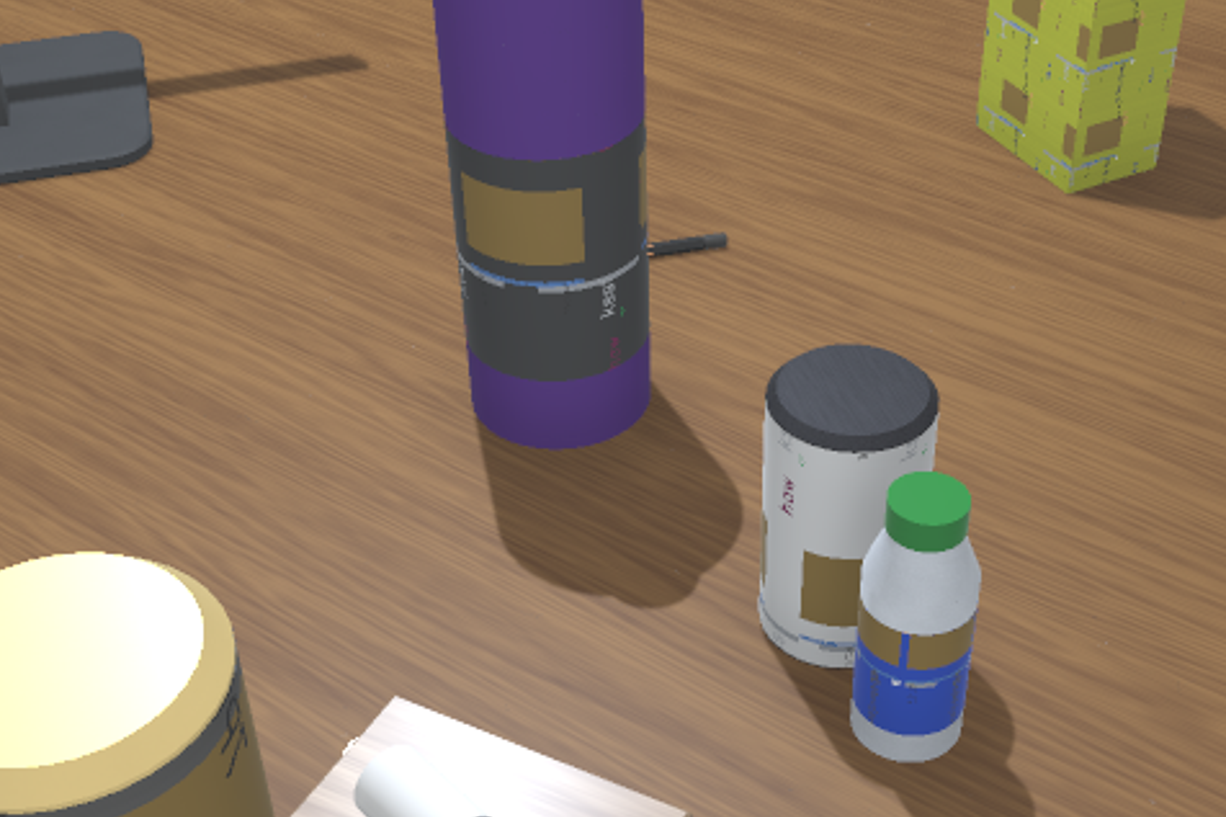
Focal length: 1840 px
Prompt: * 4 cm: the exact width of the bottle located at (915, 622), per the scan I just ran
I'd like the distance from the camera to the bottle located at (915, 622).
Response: About 63.2 cm.

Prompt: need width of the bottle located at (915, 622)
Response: 4 cm.

